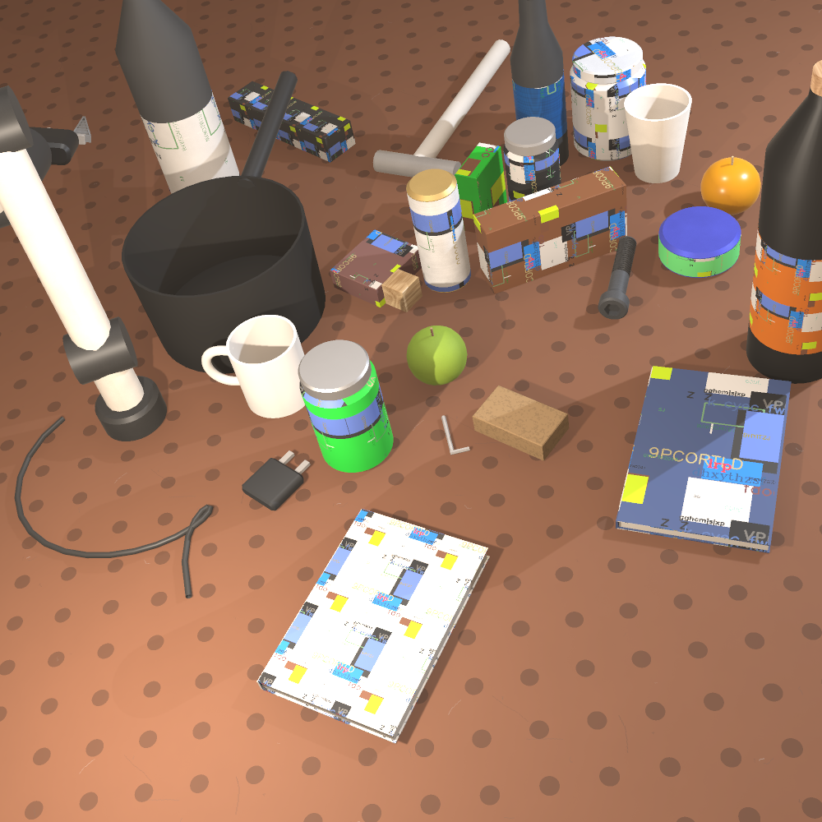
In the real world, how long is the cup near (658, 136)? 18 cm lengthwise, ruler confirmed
18 cm
